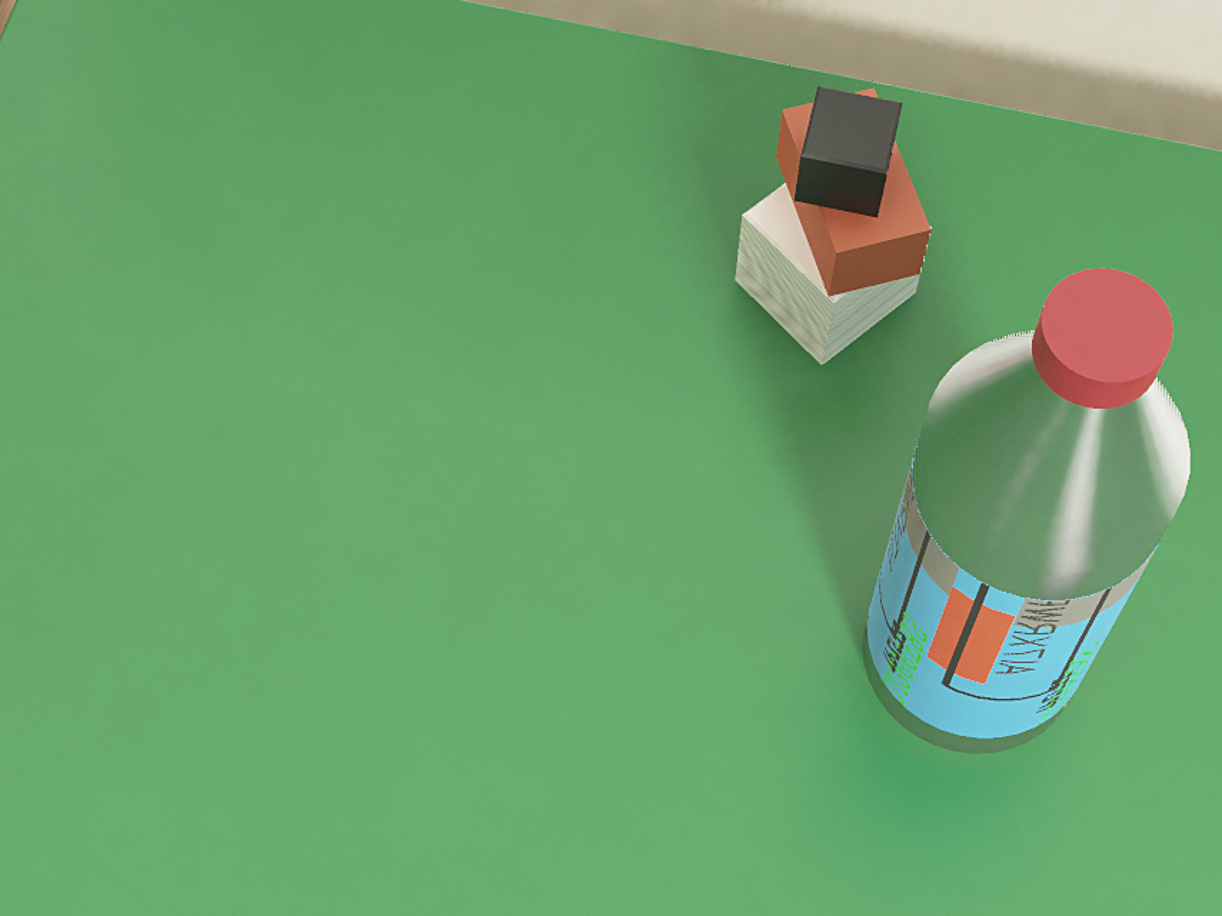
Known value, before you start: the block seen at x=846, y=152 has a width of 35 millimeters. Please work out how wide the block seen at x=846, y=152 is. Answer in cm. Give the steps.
Physical size ~ 3.5 cm (given)
No estimate is needed, so the answer is 3.5 cm.
